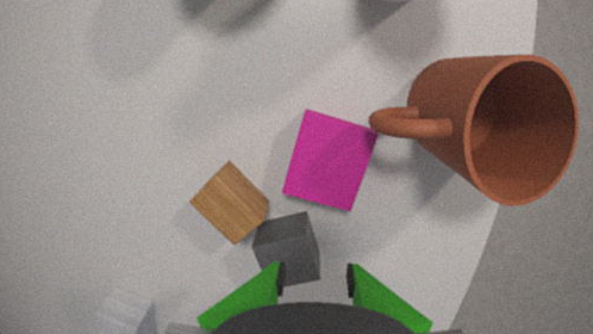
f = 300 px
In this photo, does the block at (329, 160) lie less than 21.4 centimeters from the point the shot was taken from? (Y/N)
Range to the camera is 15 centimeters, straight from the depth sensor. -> Y
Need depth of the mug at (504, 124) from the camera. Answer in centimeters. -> roughly 14.2 centimeters
